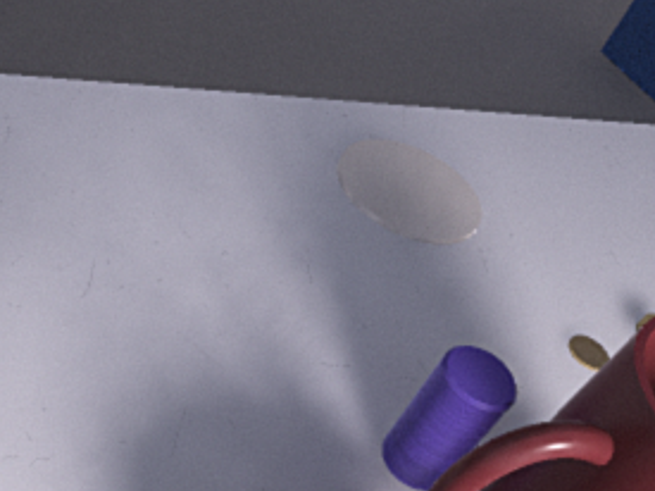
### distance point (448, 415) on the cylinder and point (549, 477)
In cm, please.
about 4.2 cm

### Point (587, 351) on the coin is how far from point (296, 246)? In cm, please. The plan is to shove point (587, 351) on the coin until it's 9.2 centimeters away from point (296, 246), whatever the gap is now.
about 15.9 cm

